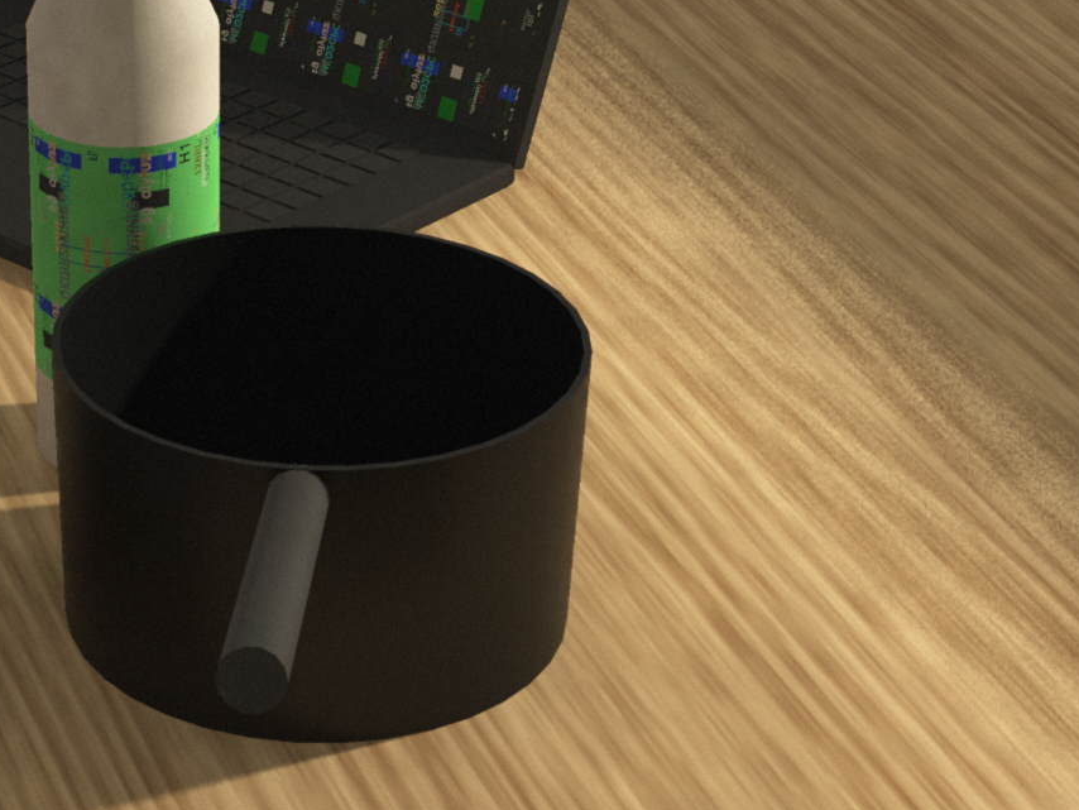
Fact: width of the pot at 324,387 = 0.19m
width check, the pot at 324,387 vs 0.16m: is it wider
Yep.

